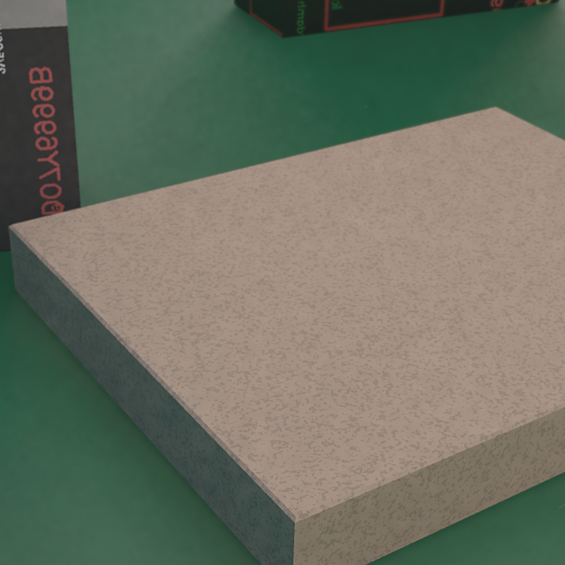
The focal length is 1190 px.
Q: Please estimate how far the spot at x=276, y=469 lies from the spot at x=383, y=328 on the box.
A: Roughly 0.066 m.
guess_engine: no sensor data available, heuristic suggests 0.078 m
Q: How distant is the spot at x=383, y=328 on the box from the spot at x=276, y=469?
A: 0.066 m
